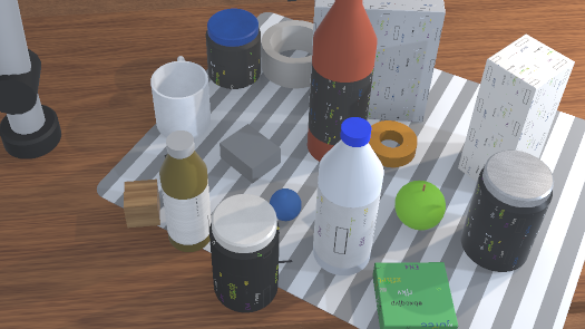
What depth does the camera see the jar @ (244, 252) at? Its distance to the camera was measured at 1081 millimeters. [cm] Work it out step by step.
Distance ≈ 108.1 cm (your figure)
Answer: 108.1 cm
